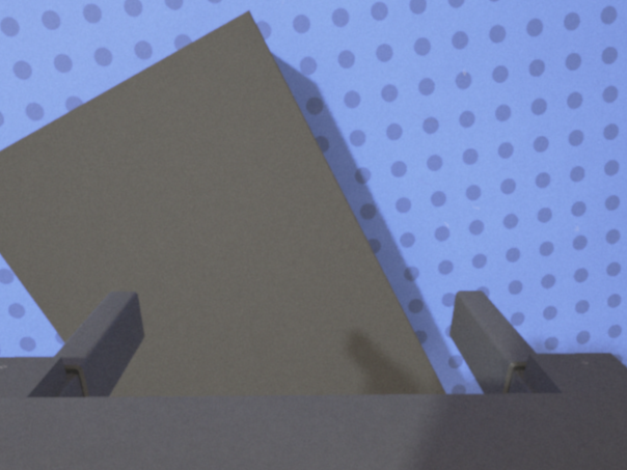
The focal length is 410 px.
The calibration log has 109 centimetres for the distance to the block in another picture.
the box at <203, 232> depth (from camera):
20 centimetres
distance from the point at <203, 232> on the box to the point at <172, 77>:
7 centimetres
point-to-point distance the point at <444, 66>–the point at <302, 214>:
13 centimetres
